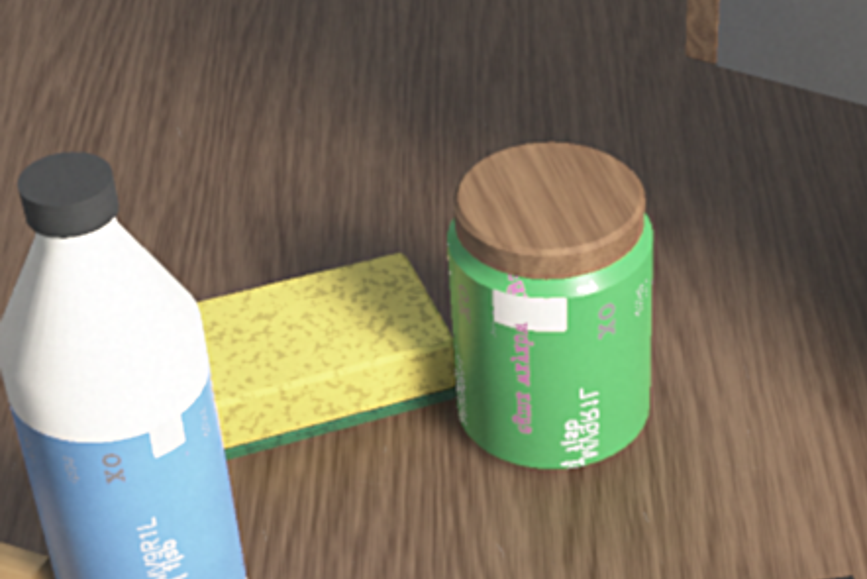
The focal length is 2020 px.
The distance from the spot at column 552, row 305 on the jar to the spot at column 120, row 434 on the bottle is 0.183 m.
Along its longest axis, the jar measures 0.133 m.
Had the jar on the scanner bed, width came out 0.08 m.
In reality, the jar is 0.08 m wide.
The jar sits 0.788 m from the camera.
